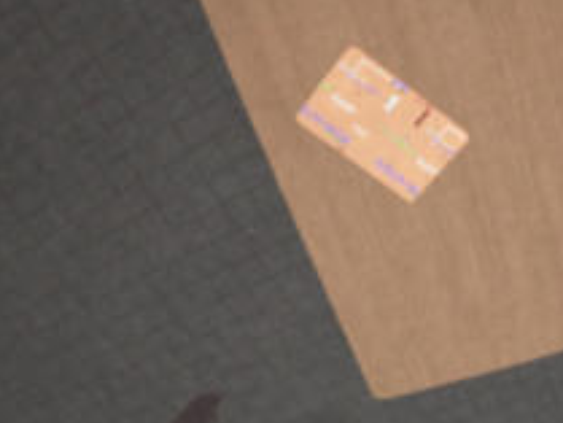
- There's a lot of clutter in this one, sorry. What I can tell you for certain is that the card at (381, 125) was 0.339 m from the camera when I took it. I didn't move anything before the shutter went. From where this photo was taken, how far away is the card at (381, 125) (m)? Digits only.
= 0.339
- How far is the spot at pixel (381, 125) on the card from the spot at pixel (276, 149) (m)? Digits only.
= 0.063
